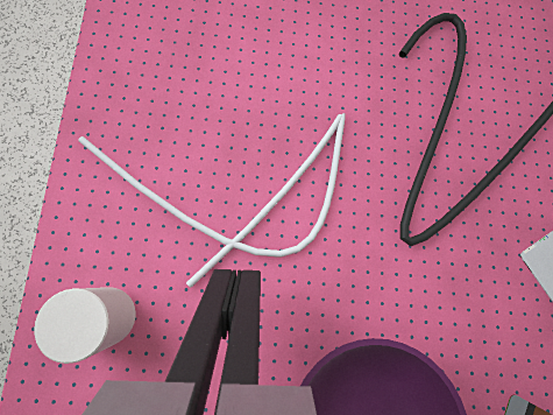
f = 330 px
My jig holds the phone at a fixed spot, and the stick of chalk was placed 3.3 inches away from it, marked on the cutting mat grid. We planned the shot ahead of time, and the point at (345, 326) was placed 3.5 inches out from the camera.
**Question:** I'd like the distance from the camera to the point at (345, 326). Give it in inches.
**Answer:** The camera is 3.5 inches from the point at (345, 326).

